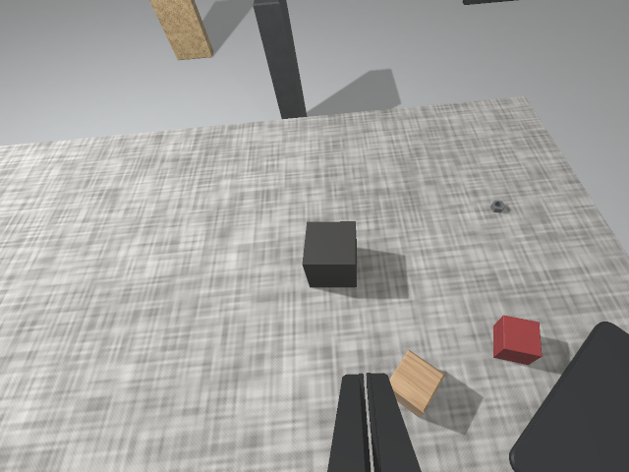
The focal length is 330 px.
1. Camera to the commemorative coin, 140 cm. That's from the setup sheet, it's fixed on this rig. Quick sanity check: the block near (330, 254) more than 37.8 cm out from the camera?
Nope.
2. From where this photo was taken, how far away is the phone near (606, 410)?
23.3 cm.
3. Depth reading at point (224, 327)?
32.7 cm.
